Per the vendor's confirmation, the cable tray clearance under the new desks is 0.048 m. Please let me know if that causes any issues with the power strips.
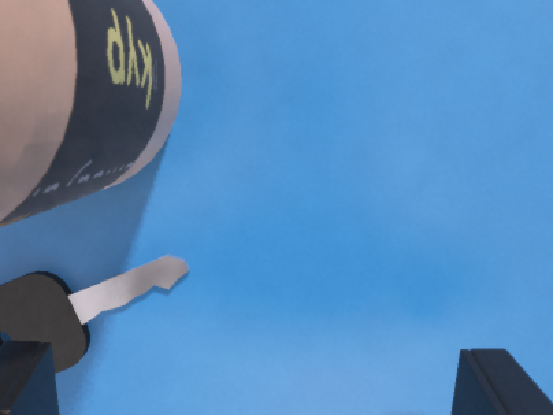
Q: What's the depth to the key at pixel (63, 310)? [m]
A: 0.135
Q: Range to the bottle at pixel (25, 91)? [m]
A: 0.061
